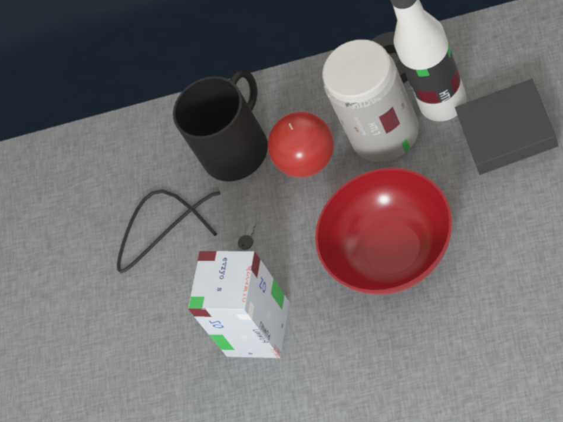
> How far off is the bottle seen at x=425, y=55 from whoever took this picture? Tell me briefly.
Roughly 1.71 m.
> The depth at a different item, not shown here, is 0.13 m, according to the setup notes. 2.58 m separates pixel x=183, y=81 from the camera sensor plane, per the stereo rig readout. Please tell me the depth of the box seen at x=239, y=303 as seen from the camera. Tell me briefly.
It's 1.74 m away.
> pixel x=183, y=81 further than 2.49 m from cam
yes
